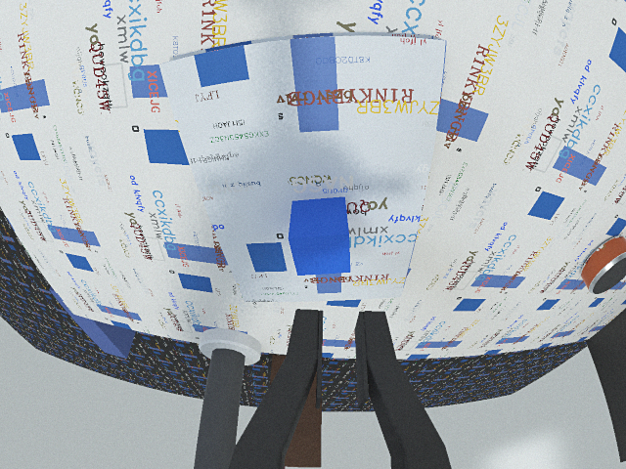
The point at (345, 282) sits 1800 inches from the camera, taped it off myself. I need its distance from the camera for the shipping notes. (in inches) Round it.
I think there's been a mix-up: it looks like 10 inches, not 1800 inches.
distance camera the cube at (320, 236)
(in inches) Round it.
Approx. 7 inches.
